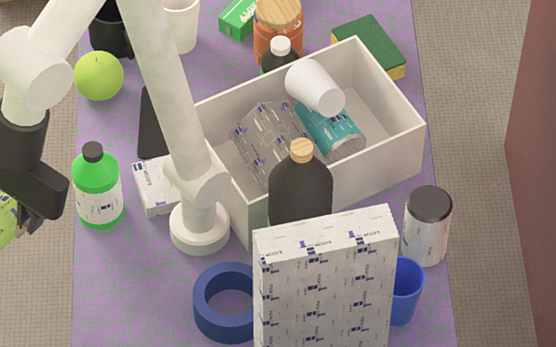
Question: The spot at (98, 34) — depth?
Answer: 2.62 m

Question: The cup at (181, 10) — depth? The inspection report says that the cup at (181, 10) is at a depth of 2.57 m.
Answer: 2.57 m

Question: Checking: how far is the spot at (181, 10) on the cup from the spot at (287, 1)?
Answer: 0.17 m

